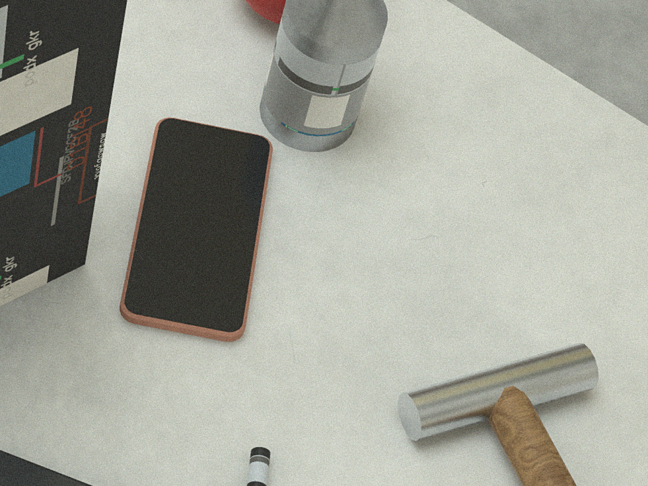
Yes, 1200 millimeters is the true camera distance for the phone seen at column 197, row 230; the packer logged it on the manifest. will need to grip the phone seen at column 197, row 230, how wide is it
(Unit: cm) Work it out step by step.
Distance = 120.0 cm (your figure)
Opposite edges: (137, 217), (258, 241)
Size in the image = √((258 - 137)² + (241 - 217)²) = 123 px
Focal length ≈ 2040 px
Physical size = distance · size in the image / focal length = 120.0 · 123 / 2040 = 7.2 cm
